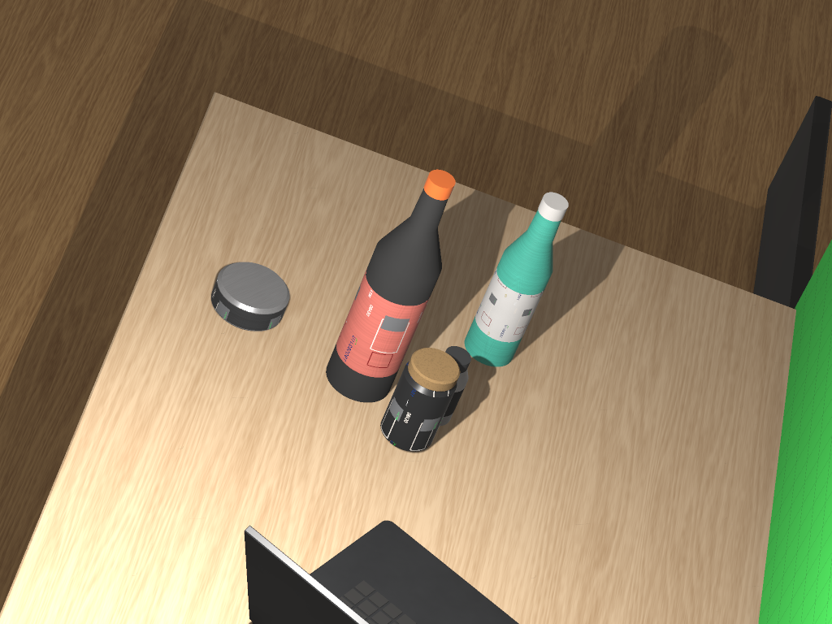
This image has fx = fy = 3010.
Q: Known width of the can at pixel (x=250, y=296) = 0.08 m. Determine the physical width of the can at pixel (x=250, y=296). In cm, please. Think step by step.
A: Real size = 8.0 cm (from the question)
Answer: 8.0 cm
